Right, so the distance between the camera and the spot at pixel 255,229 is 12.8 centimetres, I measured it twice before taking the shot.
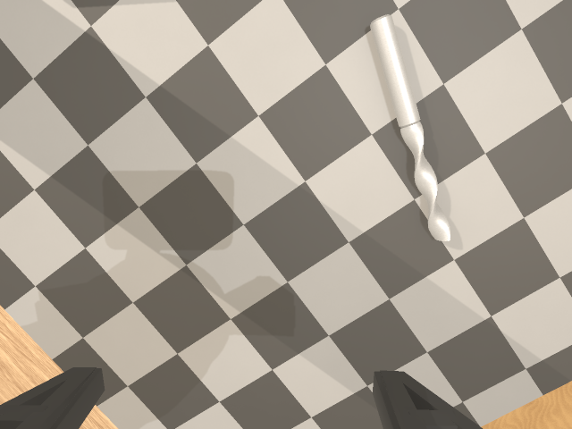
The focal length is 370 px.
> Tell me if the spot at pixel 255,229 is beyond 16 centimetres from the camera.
No
